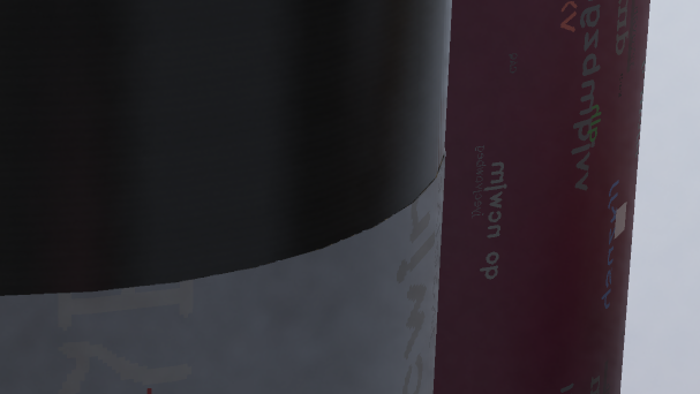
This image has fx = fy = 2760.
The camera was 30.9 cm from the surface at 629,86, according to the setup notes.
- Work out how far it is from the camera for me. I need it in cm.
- 30.9 cm
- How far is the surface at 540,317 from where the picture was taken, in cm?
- About 30.4 cm
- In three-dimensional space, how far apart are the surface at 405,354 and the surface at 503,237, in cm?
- About 12.2 cm
